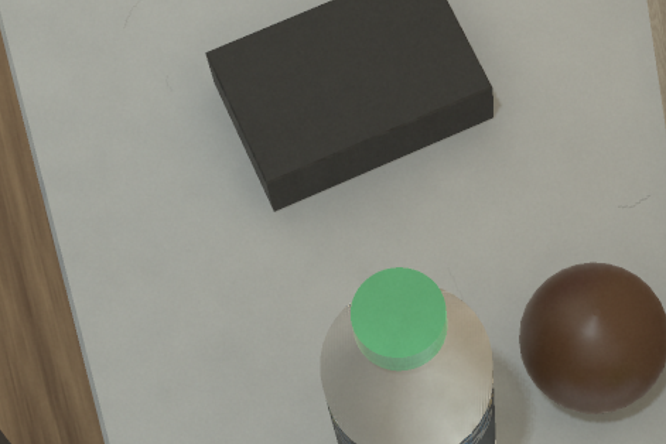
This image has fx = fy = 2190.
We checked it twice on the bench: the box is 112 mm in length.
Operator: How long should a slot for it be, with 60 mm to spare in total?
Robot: 172 mm.
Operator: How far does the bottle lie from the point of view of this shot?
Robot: 810 mm.
